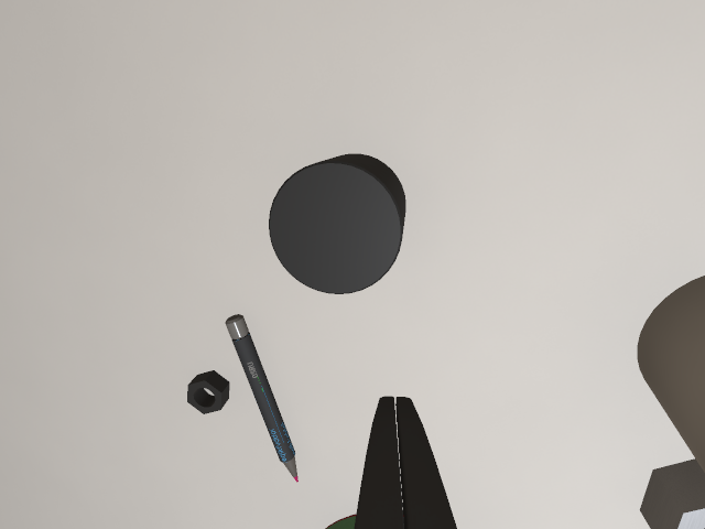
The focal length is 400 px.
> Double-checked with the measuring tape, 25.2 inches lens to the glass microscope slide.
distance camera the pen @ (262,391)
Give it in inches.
I'd say 6.8 inches.
